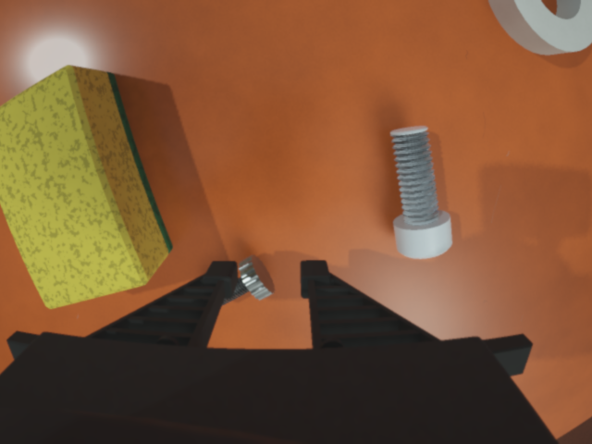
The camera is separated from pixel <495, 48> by 13.7 cm.
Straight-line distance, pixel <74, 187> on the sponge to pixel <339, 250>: 11.4 cm.
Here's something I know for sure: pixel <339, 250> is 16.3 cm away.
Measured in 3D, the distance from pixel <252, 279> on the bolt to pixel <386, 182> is 7.1 cm.
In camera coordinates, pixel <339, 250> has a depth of 16.3 cm.
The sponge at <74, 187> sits 11.2 cm from the camera.
